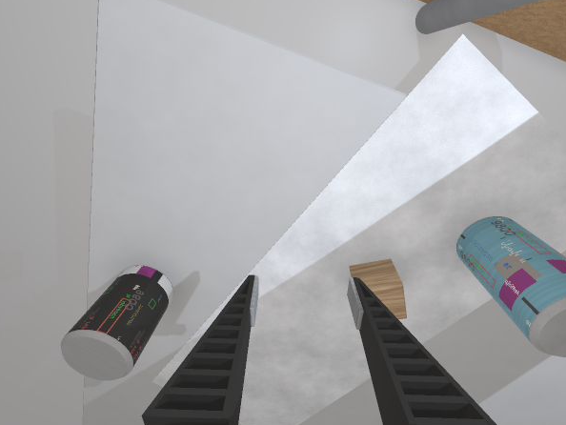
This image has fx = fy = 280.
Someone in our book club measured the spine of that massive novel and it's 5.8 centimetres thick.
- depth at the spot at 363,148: 28 centimetres
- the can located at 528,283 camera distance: 22.6 centimetres
